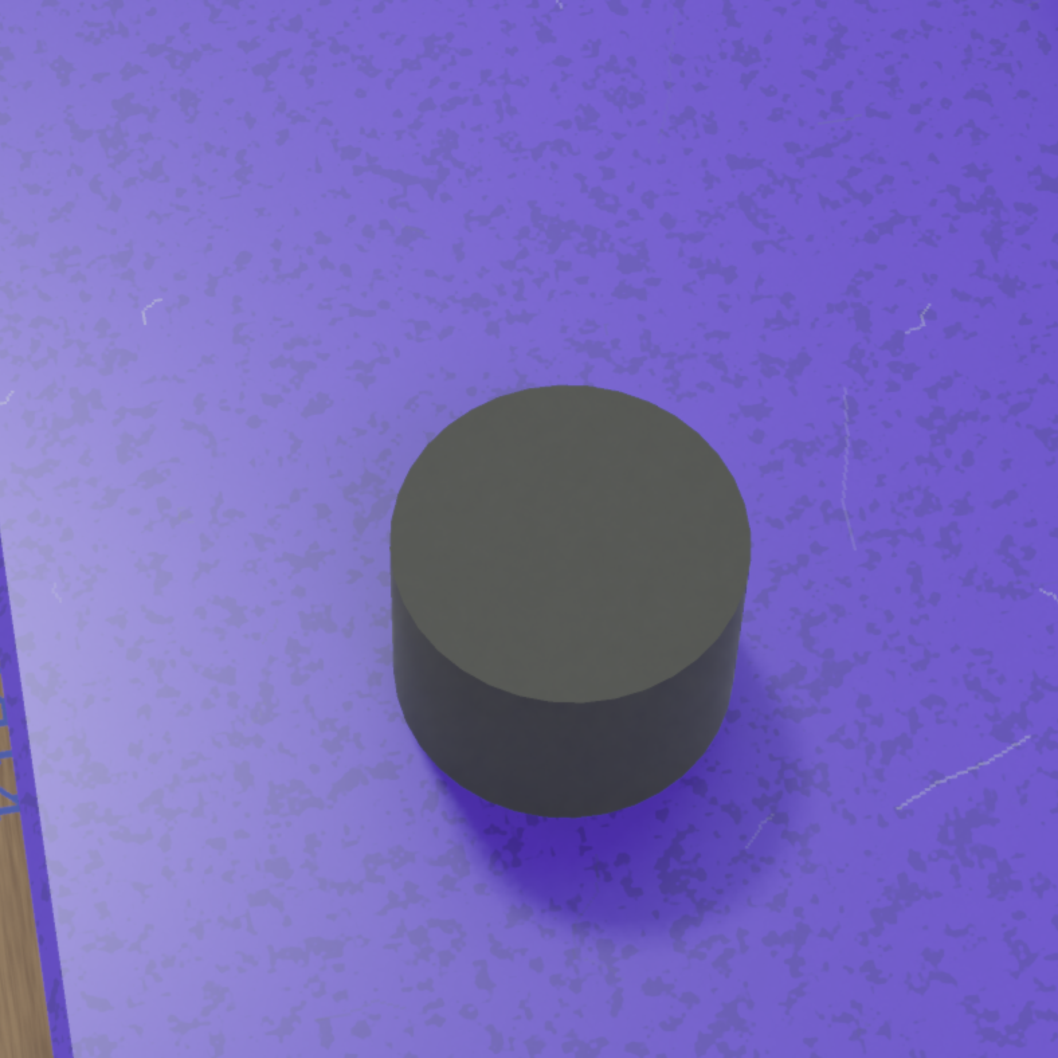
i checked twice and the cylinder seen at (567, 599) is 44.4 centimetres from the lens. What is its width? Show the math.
Depth ≈ 44.4 cm (as stated)
Endpoints: (391, 601), (744, 601)
Size in pixels = 744 - 391 = 353 px
Focal length ≈ 3880 px
Physical size = depth * size in pixels / focal length = 44.4 * 353 / 3880 = 4.0 cm
